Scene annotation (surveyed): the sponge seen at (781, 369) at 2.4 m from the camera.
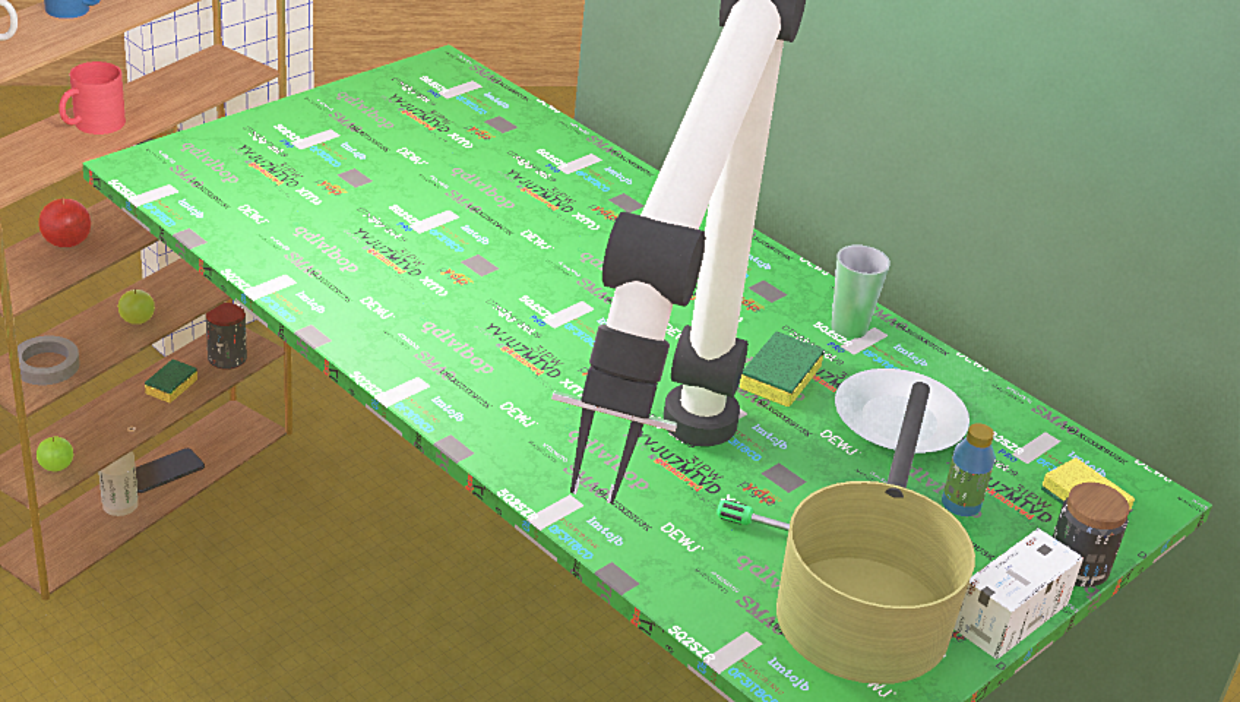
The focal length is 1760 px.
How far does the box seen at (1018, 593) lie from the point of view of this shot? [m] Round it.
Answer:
2 m
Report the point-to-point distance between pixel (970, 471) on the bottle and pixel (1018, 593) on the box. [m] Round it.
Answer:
0.2 m
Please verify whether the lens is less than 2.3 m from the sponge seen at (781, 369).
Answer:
nope
